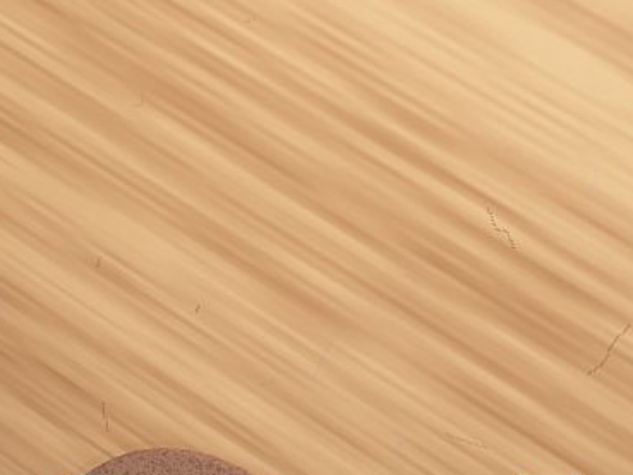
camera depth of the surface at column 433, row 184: 19.1 centimetres
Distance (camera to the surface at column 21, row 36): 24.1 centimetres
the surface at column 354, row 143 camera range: 21.2 centimetres
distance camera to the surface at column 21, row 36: 24.1 centimetres
